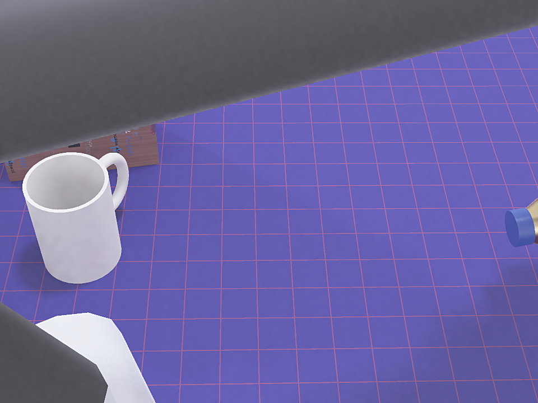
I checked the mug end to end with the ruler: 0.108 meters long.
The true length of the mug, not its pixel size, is 0.108 meters.
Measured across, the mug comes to 0.066 meters.
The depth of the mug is 0.607 meters.
